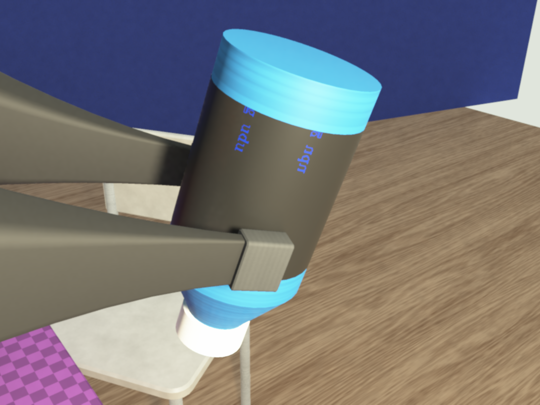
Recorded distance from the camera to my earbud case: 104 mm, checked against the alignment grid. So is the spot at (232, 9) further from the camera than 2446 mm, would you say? yep
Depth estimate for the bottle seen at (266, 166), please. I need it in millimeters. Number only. 185
